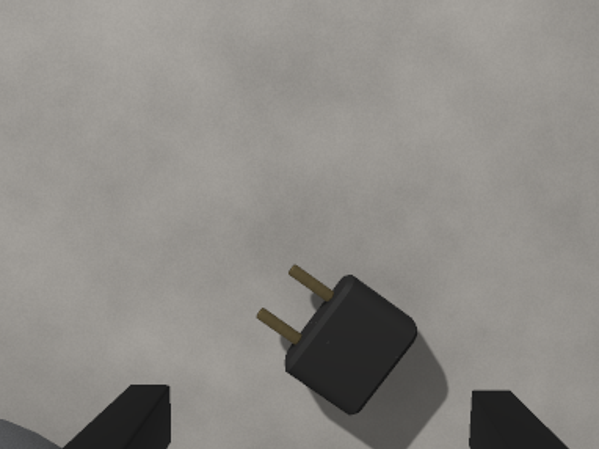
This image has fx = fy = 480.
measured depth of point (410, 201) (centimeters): 17.2
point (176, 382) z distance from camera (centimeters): 18.2
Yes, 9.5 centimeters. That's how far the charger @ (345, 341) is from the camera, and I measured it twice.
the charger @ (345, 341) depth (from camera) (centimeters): 9.5
